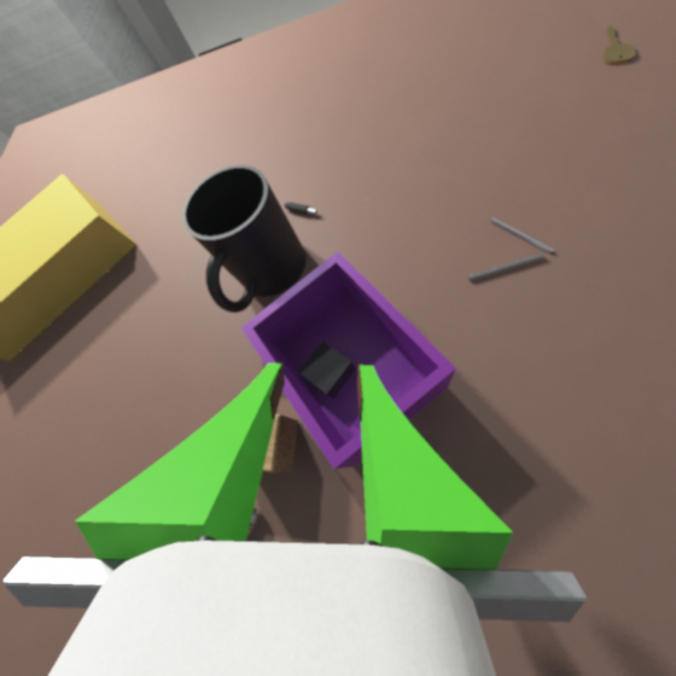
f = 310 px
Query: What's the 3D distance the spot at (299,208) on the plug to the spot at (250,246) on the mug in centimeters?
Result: 11.2 cm
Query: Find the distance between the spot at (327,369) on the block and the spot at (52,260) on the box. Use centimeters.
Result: 32.9 cm
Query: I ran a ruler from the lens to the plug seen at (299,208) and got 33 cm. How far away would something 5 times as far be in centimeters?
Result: 165 cm
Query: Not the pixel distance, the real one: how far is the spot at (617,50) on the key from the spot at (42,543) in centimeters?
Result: 71.9 cm
